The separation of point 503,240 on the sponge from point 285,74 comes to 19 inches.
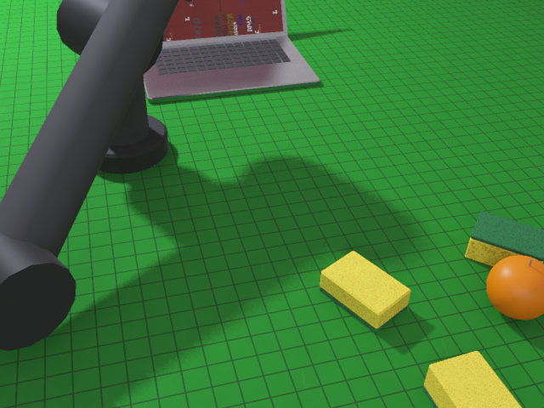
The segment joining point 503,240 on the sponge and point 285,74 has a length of 19 inches.
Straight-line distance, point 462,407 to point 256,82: 24.8 inches.
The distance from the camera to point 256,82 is 38.5 inches.
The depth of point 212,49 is 42 inches.
